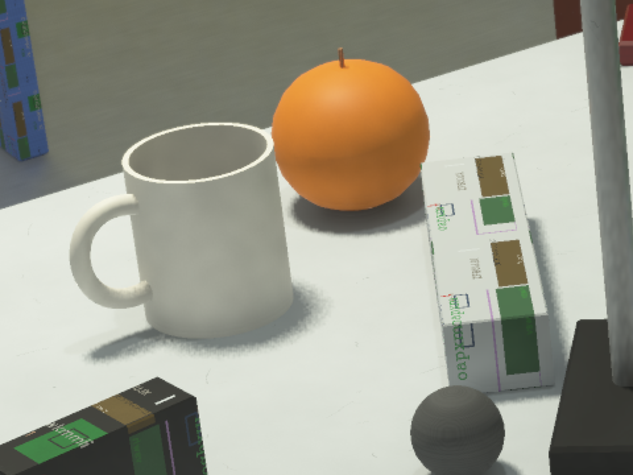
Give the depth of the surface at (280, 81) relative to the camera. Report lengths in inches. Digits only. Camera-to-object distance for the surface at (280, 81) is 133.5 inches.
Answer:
133.5
